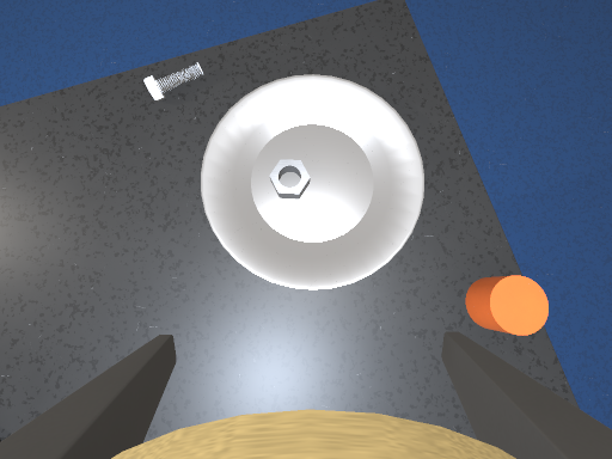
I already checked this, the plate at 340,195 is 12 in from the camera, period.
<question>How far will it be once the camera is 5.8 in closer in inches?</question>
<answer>6.2 in</answer>
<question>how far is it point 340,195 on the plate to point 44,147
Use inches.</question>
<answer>about 10.5 in</answer>
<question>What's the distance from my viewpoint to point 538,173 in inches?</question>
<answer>about 36.5 in</answer>
